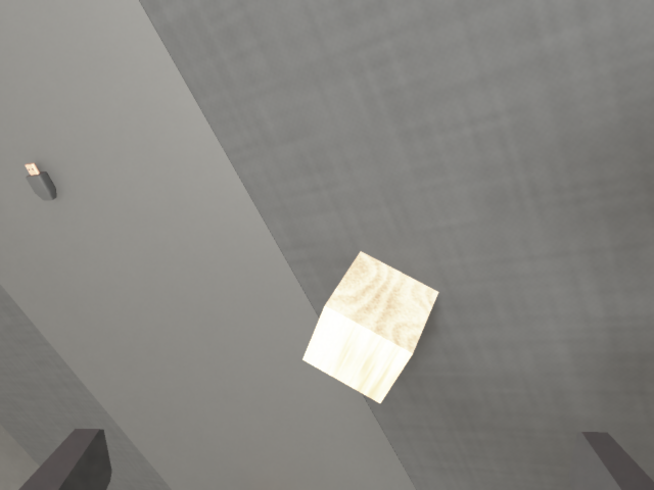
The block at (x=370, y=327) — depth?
I'd say 22.2 cm.
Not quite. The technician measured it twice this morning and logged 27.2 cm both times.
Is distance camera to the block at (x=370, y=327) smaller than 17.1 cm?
no
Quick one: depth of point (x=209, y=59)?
28 cm.
